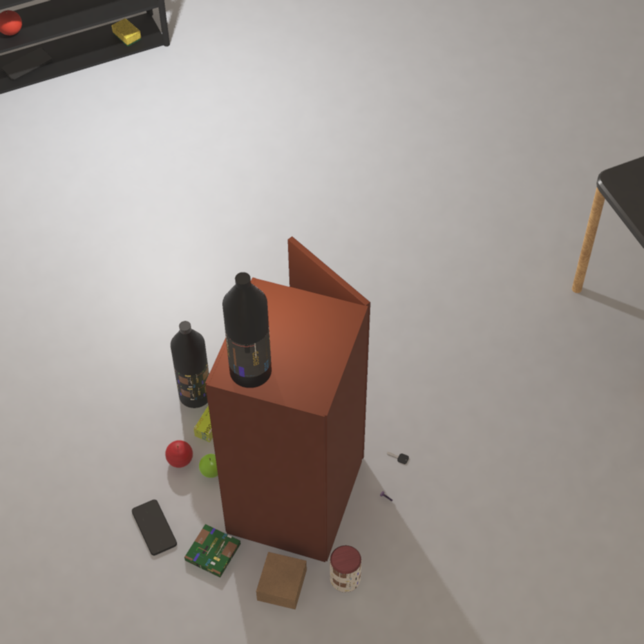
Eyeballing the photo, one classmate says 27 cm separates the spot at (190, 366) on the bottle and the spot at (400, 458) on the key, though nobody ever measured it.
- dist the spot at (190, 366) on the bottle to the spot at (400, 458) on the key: 59 cm.
